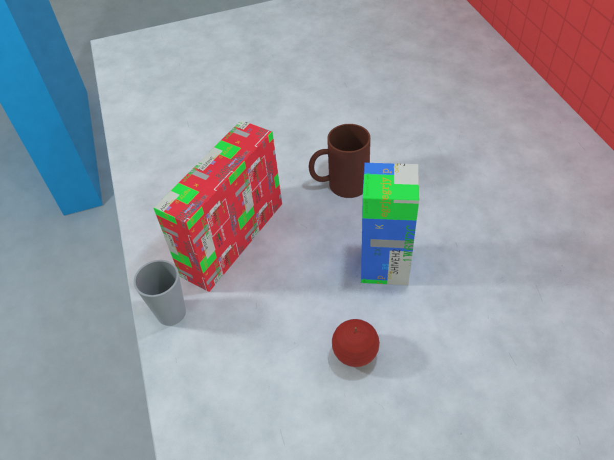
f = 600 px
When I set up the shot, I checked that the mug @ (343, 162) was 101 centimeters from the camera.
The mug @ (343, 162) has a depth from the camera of 101 centimeters.
